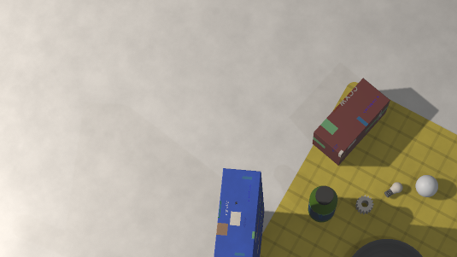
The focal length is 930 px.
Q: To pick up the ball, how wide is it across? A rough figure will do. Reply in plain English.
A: Roughly 4 cm.
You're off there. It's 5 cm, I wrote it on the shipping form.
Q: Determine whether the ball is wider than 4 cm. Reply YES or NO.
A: YES
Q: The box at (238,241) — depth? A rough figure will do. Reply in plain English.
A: It's 181 cm away.
